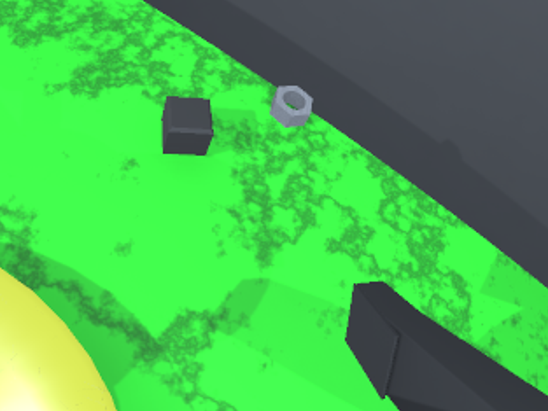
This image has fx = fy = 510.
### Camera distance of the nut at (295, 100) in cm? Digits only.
26.5

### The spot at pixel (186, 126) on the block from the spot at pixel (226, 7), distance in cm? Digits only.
40.7

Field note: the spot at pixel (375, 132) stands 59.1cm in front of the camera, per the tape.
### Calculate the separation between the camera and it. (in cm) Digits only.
59.1

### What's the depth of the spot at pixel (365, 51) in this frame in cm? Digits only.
51.9

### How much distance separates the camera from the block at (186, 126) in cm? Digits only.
21.4

